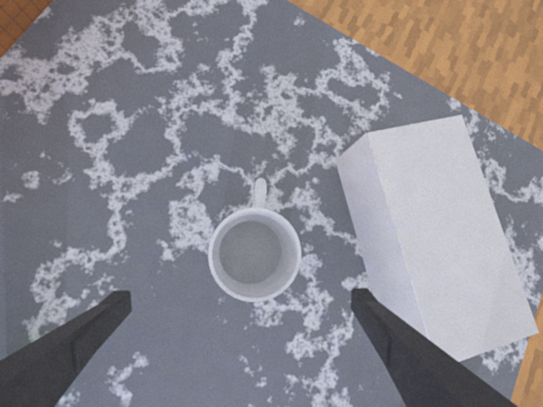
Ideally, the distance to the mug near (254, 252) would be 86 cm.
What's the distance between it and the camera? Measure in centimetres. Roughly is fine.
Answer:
32 cm
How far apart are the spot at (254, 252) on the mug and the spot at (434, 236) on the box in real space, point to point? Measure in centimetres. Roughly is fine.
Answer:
19 cm
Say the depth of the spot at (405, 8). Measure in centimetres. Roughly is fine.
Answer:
151 cm
